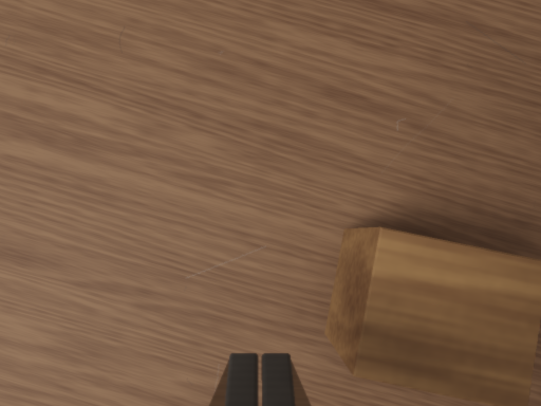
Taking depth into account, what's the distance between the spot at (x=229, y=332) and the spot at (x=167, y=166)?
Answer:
97 millimeters
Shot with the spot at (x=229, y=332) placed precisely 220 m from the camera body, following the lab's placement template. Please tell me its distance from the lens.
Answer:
I think there's been a mix-up: it looks like 216 millimeters, not 220 m.
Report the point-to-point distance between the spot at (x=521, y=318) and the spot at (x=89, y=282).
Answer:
203 millimeters
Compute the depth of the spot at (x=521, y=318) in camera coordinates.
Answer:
155 millimeters
